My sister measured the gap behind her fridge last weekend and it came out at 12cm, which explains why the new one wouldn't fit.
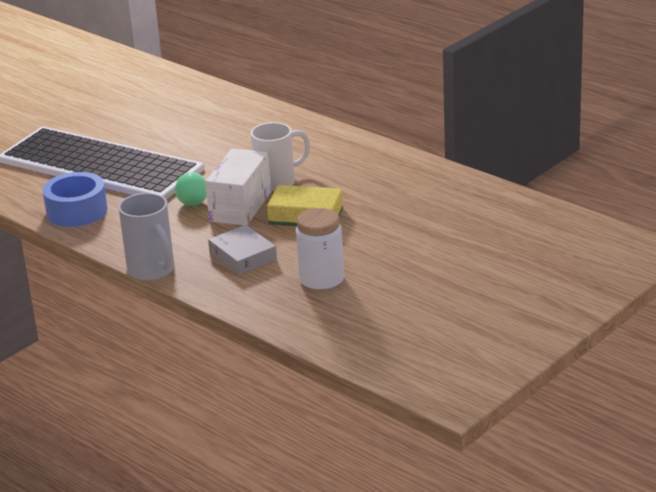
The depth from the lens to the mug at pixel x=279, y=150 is 275cm.
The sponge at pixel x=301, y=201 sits 268cm from the camera.
